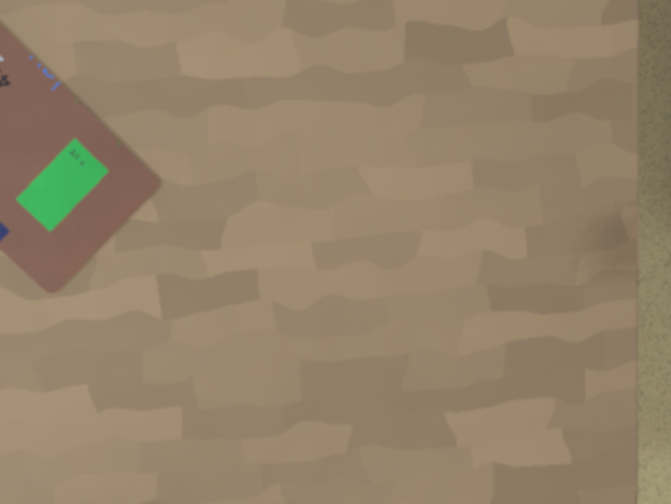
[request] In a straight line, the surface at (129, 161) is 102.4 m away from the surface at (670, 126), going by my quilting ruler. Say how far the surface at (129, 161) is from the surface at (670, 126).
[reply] It looks closer to 102.4 cm, so I'd double-check that 102.4 m.
